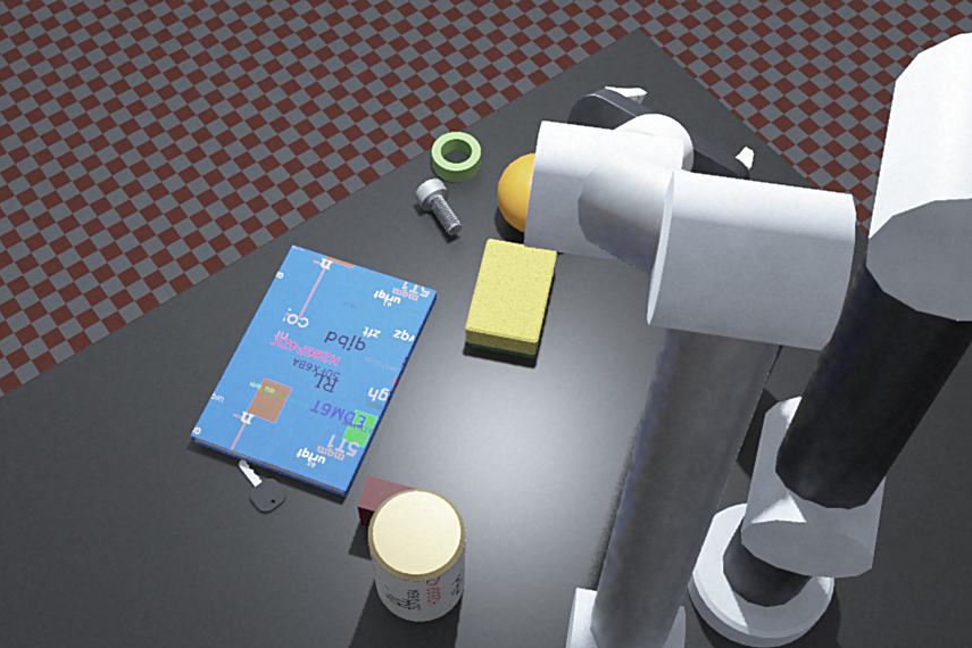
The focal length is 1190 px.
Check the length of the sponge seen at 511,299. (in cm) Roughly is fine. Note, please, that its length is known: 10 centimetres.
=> 10 centimetres
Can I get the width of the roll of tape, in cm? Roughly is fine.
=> 4 centimetres
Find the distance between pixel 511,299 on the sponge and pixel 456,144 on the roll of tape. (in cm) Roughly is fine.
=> 19 centimetres
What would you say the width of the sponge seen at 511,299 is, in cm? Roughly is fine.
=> 6 centimetres
